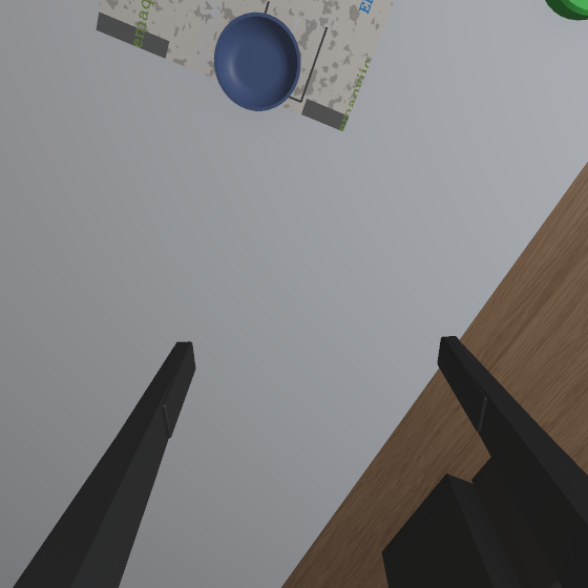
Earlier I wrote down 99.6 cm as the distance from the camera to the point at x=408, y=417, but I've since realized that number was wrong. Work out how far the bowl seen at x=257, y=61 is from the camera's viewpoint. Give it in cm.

Its depth is about 38.3 cm.

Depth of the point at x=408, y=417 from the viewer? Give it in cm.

138.8 cm from the camera.

